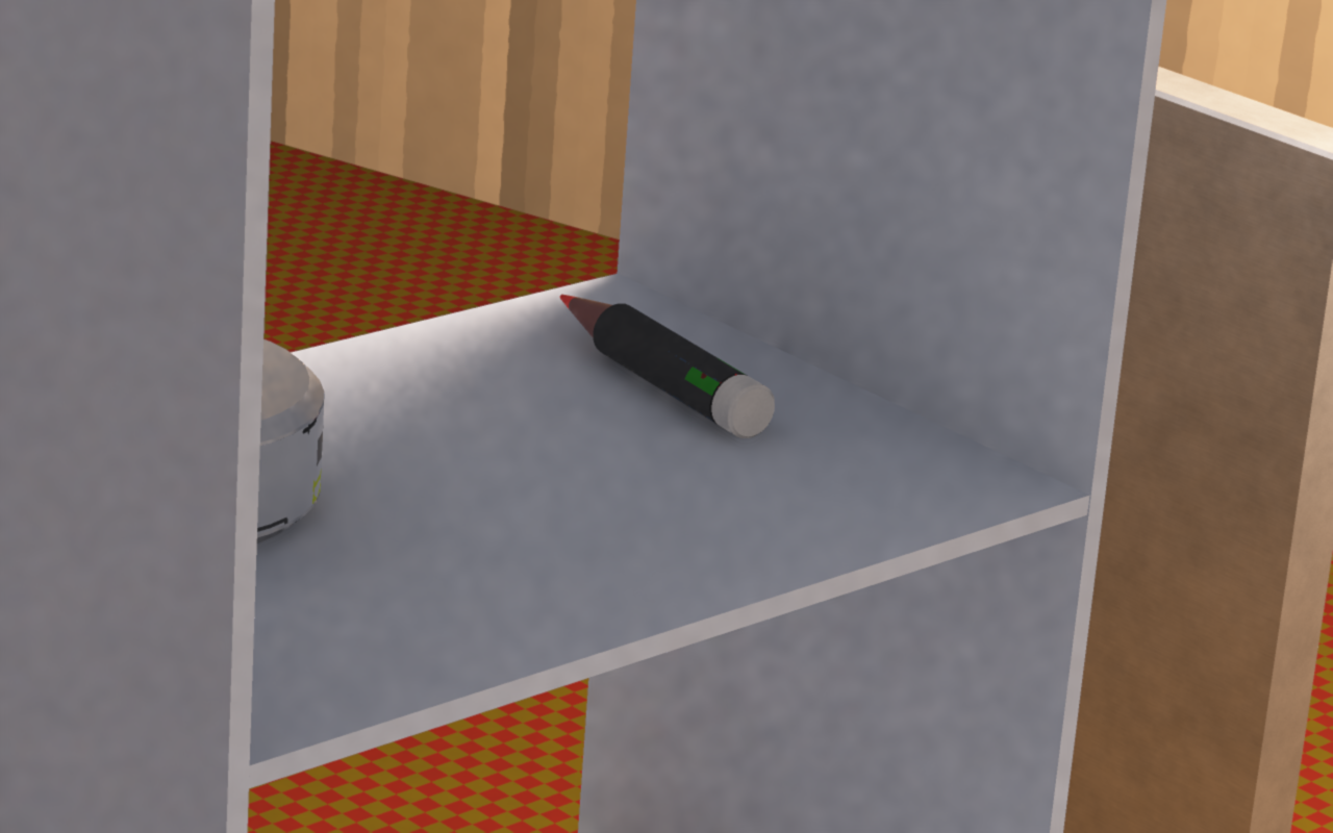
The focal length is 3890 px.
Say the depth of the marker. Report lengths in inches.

about 44.1 inches

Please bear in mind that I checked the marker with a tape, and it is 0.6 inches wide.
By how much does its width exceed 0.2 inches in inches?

0.4 inches

